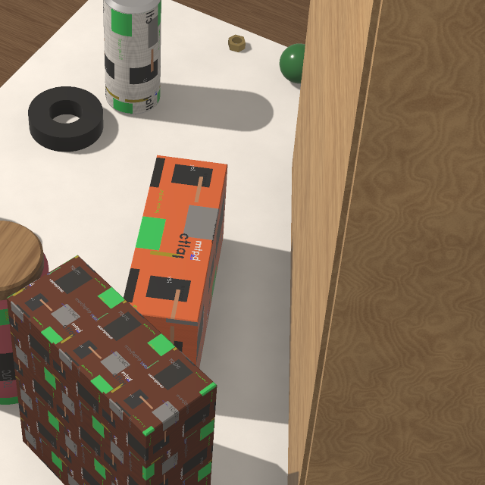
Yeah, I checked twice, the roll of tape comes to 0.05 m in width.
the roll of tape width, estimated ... 0.05 m
